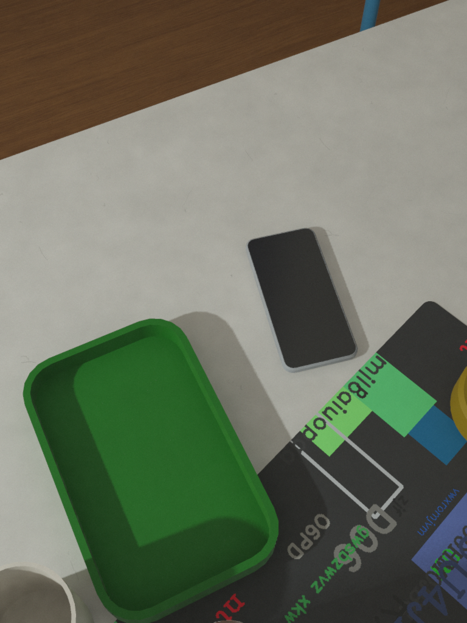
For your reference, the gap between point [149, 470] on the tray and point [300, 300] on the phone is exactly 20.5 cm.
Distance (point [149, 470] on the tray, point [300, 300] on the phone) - 20.5 cm
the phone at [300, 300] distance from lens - 72.5 cm
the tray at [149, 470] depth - 65.1 cm
